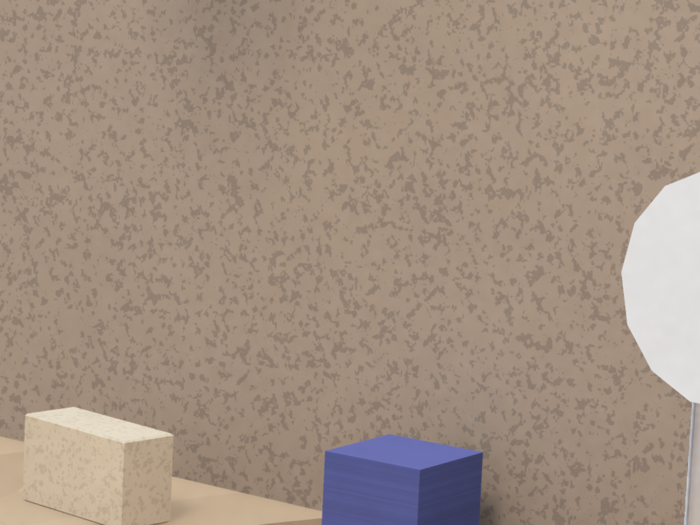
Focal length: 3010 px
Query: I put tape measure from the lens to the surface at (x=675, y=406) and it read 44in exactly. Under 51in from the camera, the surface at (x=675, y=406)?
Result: yes
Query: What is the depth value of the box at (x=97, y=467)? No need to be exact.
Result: about 47in
